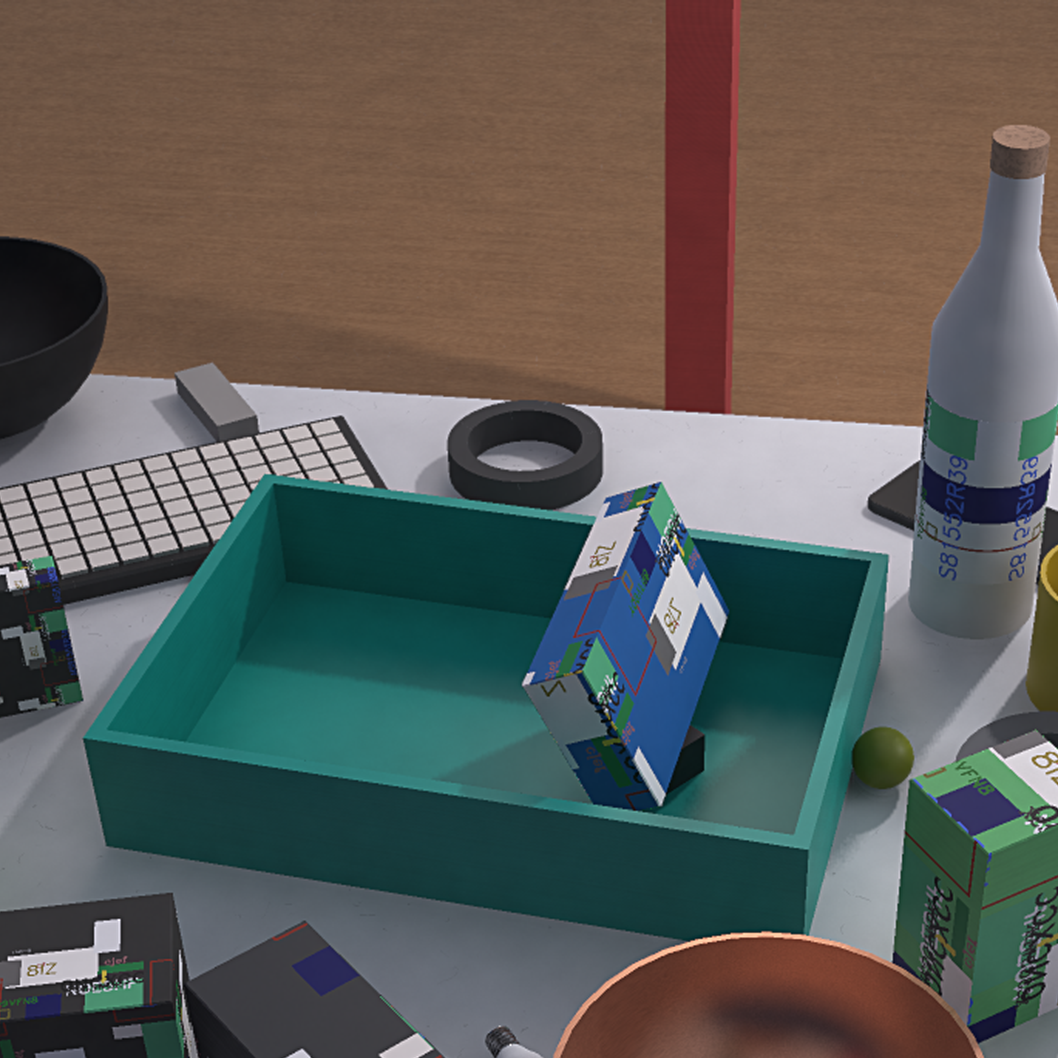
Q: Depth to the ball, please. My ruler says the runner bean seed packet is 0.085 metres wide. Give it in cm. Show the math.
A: True size ≈ 3.3 cm
Endpoints: (851, 758), (913, 758)
Size in the image = 913 − 851 = 62 px
Focal length ≈ 2210 px
Distance = focal length × true size ÷ size in the image = 2210 × 3.3 ÷ 62 = 117.6 cm
